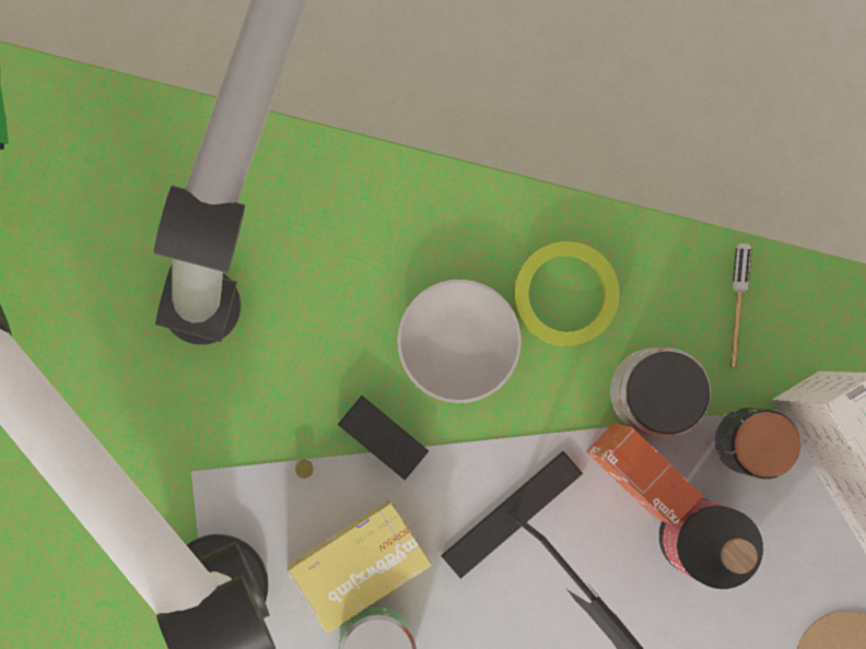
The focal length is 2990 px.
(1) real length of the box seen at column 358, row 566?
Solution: about 0.12 m
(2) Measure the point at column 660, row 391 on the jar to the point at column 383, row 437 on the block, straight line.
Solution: about 0.29 m
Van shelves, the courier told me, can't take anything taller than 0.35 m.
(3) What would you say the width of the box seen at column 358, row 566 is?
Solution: about 0.07 m
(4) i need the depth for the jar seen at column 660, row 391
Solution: about 2.83 m
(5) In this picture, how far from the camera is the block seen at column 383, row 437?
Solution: about 2.94 m
